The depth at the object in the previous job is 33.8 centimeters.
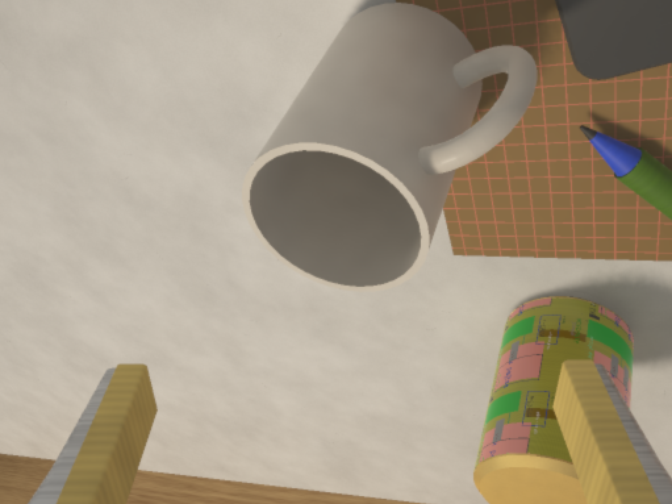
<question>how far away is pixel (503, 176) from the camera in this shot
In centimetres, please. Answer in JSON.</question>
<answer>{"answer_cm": 32.7}</answer>
